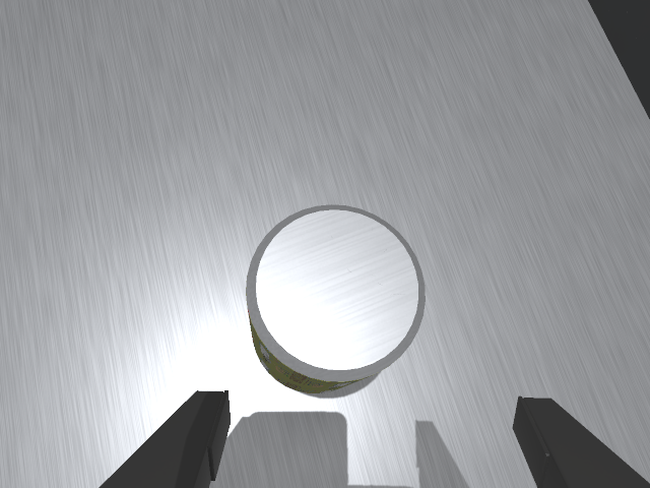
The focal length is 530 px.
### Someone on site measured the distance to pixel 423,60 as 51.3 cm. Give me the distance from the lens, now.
51.3 cm

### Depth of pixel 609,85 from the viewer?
approximately 52.8 cm

